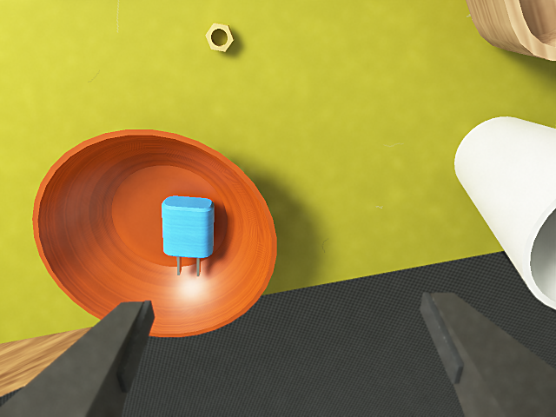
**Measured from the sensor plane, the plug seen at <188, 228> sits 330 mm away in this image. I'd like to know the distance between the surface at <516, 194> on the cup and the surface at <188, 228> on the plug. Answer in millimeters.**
Straight line: 226 mm.

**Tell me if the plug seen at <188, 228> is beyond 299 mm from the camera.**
Yes.

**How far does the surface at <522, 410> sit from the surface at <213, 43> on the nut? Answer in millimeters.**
Straight line: 273 mm.

